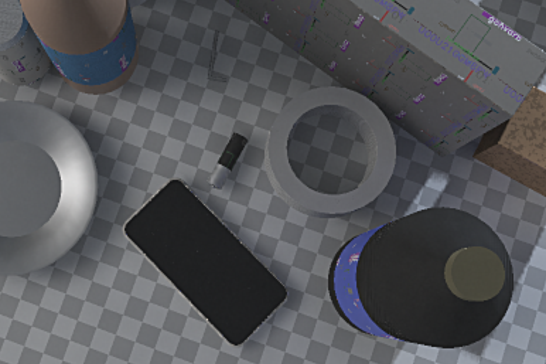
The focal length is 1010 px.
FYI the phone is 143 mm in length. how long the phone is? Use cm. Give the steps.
Physical span = 14.3 cm (your figure)
Answer: 14.3 cm
